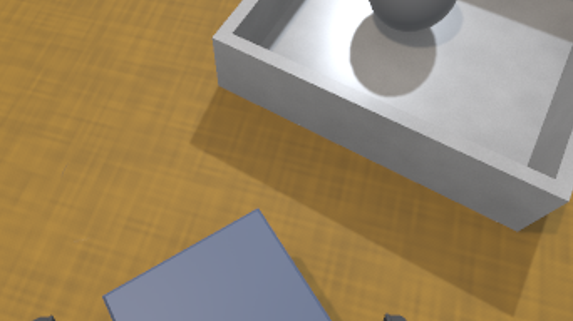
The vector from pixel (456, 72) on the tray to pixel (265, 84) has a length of 9.8 centimeters.
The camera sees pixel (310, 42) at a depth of 23.4 centimeters.
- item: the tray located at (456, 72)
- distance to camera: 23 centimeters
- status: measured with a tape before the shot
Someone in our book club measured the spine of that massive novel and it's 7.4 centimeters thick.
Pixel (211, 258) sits 12.9 centimeters from the camera.
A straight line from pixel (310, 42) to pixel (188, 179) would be 9.7 centimeters long.
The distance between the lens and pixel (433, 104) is 22 centimeters.
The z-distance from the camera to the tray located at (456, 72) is 23 centimeters.
